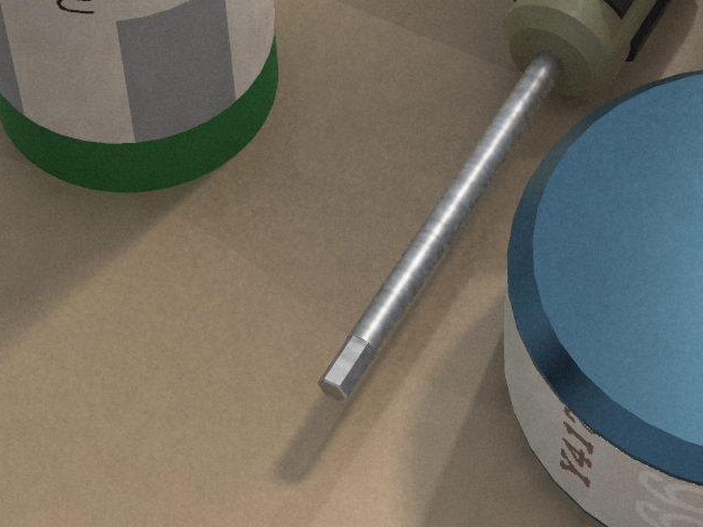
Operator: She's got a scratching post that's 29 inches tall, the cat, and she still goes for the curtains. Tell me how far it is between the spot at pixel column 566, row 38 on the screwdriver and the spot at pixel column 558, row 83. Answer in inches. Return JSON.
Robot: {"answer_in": 0.5}
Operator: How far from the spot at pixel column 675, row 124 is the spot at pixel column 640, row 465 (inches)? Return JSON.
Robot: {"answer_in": 2.5}
